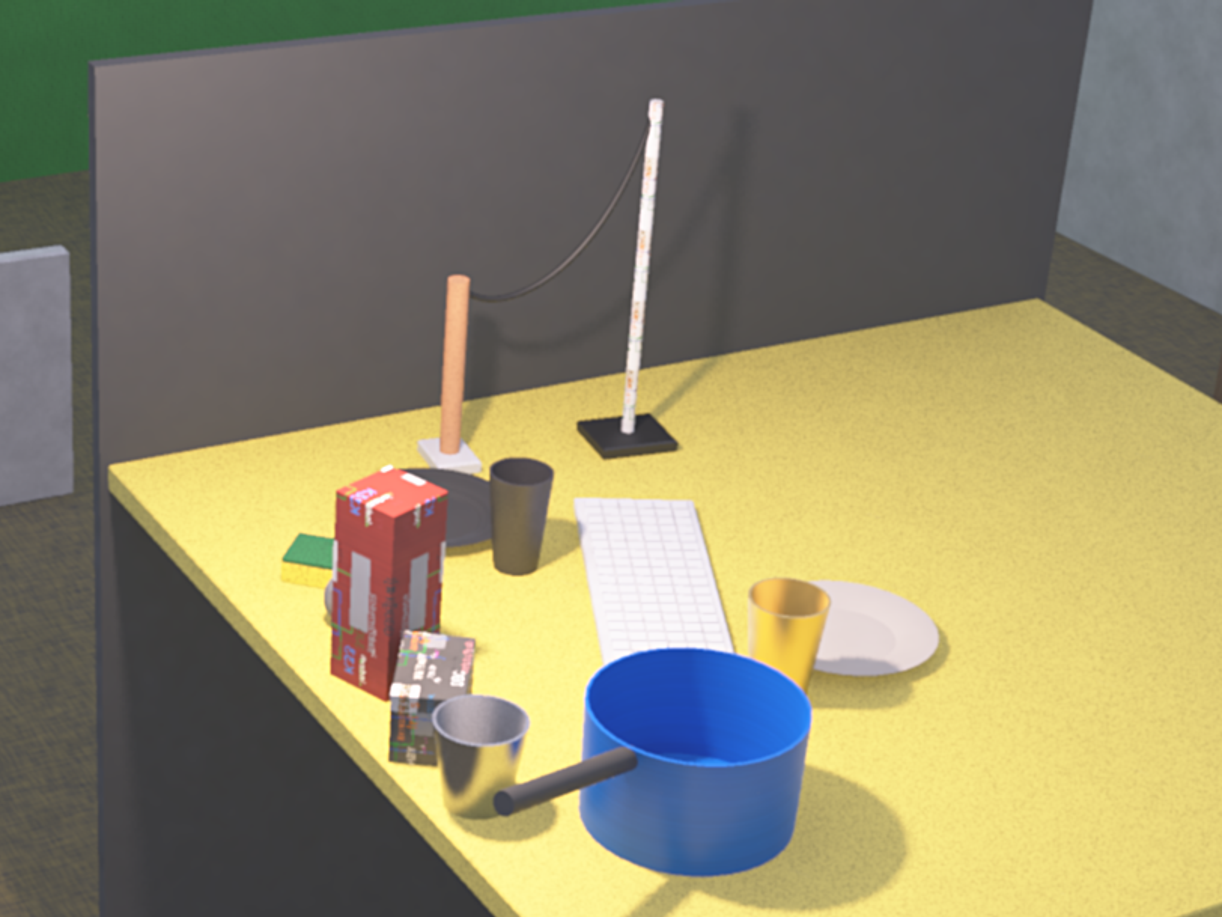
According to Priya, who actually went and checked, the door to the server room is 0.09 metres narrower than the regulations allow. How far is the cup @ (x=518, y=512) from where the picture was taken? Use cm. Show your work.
True size ~ 12.1 cm
Opposite edges: (522, 458), (522, 575)
Apparent size = 575 - 458 = 117 px
Focal length ~ 2690 px
Distance from the camera = focal length * true size / apparent size = 2690 * 12.1 / 117 = 278.2 cm
